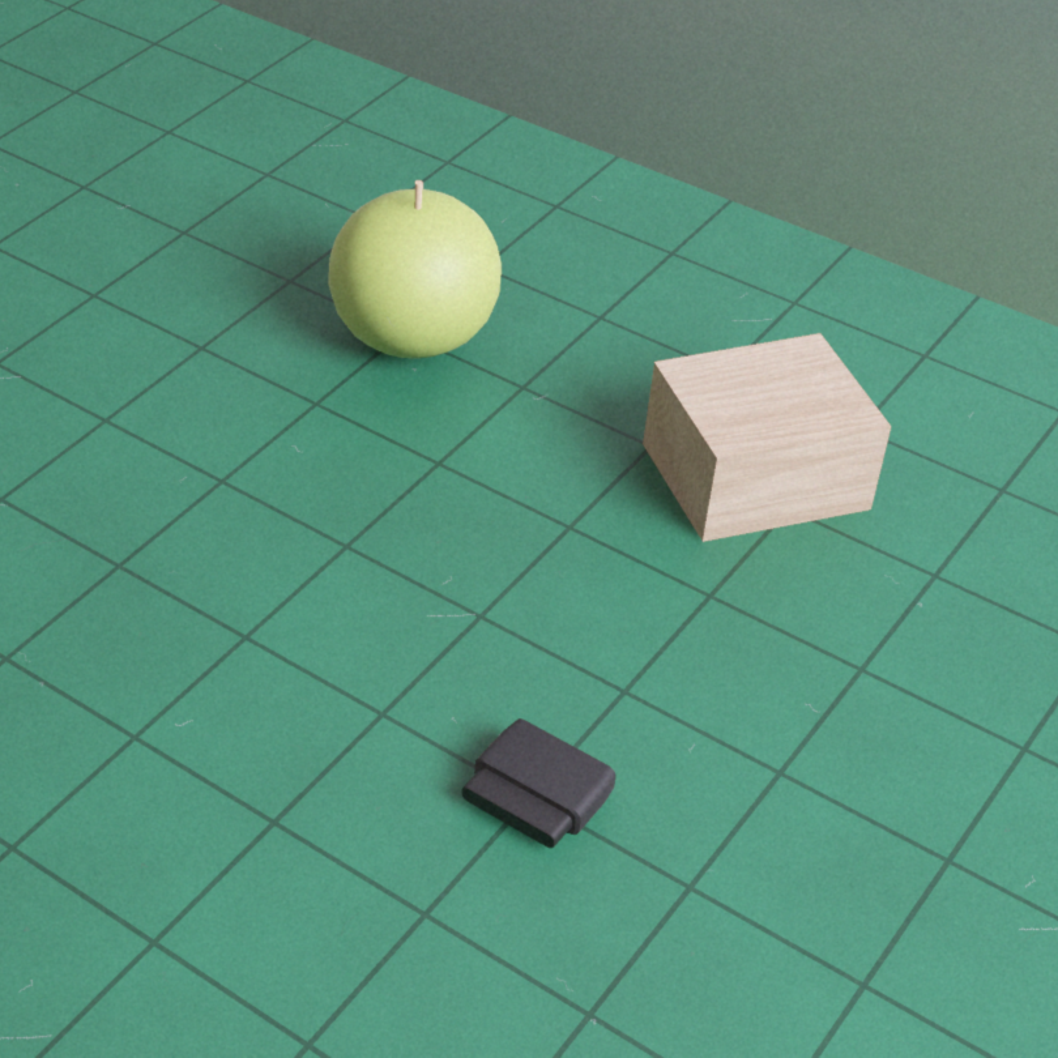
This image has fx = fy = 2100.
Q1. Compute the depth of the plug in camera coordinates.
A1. approximately 59 centimetres

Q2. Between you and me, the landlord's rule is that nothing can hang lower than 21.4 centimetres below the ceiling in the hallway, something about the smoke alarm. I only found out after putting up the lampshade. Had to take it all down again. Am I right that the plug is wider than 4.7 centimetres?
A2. no

